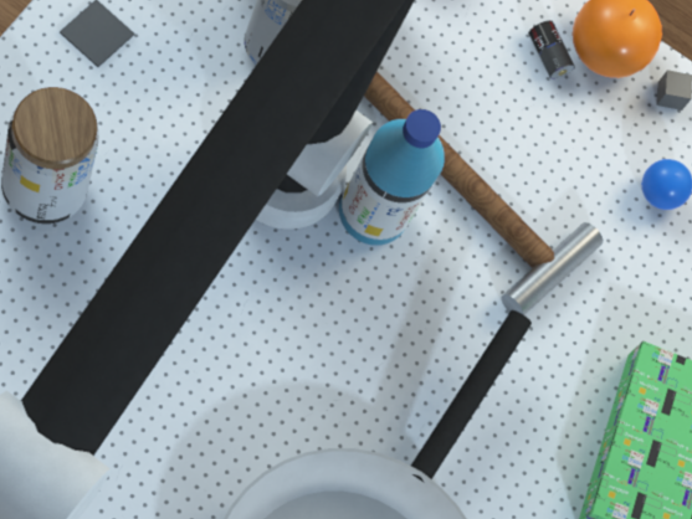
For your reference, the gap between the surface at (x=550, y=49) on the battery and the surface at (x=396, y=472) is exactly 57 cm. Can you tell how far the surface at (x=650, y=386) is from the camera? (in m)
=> 2.29m
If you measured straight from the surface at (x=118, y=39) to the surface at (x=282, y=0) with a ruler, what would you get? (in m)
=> 0.23m
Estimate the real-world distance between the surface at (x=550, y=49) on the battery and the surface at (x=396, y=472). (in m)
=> 0.57m
